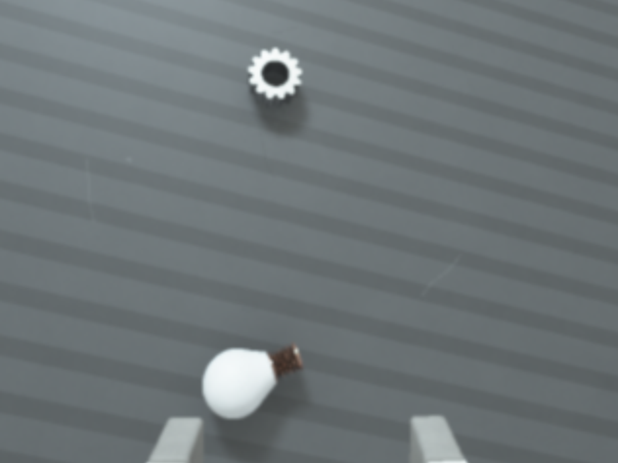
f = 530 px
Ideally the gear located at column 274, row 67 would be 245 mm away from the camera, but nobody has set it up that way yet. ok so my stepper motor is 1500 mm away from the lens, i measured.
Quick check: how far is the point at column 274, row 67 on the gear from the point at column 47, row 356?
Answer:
Approximately 181 mm
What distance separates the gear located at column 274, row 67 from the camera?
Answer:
Approximately 280 mm
